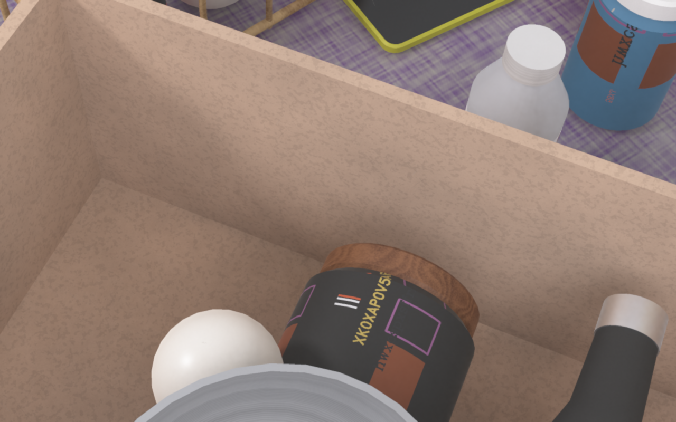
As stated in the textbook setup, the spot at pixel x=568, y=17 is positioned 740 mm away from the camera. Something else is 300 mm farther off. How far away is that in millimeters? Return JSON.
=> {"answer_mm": 1040}
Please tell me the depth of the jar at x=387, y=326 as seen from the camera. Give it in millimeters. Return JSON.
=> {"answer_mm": 483}
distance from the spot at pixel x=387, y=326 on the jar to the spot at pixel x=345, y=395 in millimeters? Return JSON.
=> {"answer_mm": 59}
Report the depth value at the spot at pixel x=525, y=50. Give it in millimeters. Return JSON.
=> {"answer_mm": 542}
